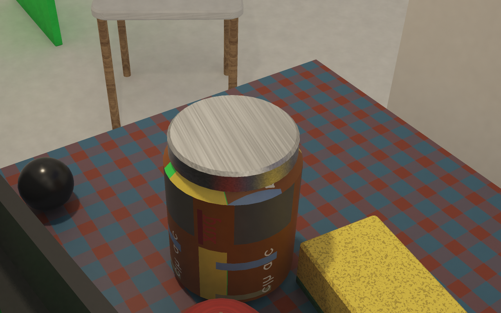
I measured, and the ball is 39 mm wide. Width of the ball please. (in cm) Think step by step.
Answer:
Real size = 3.9 cm (as stated)
No estimate is needed, so the answer is 3.9 cm.
